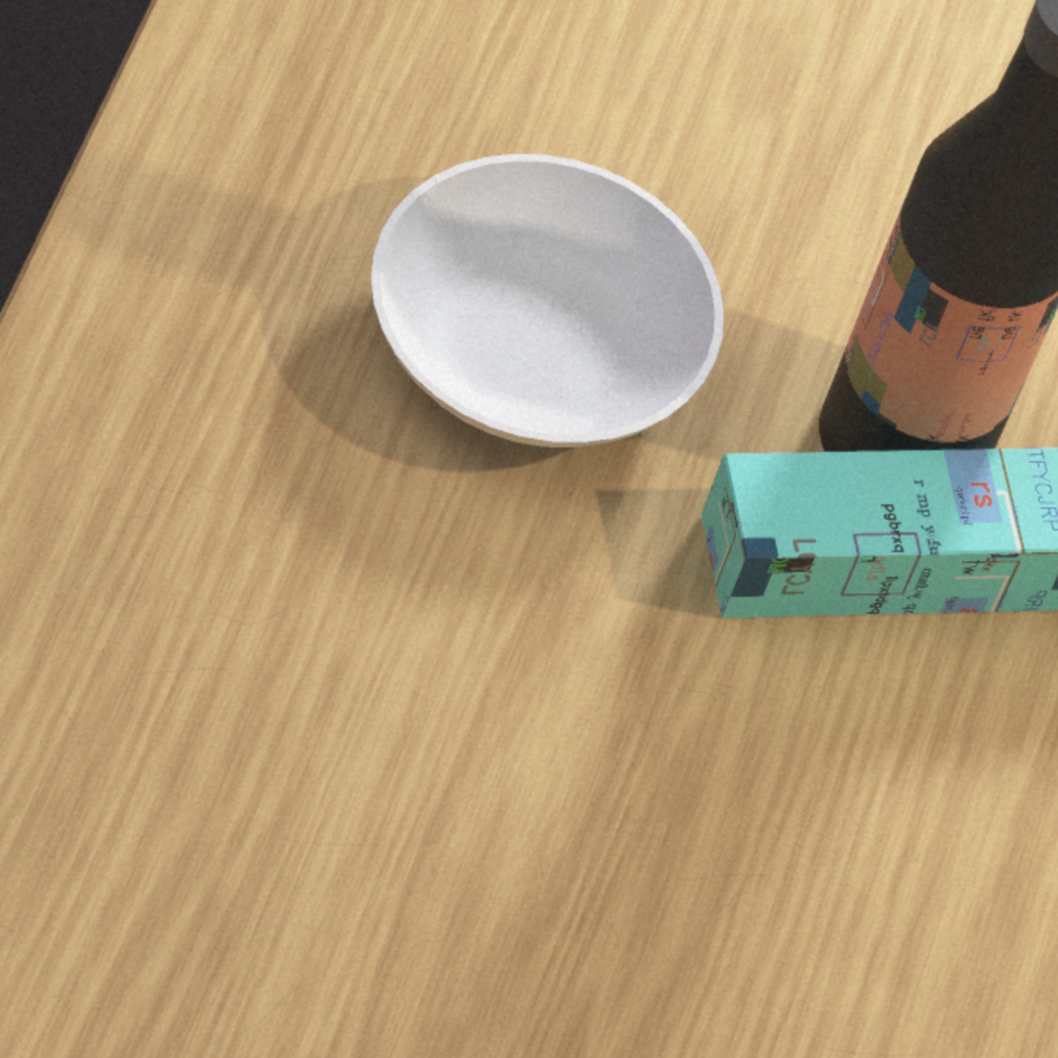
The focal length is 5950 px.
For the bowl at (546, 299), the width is 0.12 m.
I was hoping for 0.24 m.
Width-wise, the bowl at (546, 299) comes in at 0.12 m.
